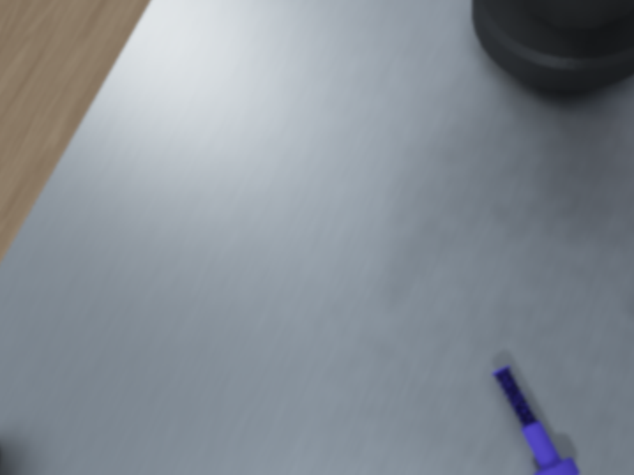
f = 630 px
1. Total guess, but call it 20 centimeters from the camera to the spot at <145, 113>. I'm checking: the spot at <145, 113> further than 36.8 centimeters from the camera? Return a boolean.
False
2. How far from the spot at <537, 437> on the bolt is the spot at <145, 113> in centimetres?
23.2 centimeters.
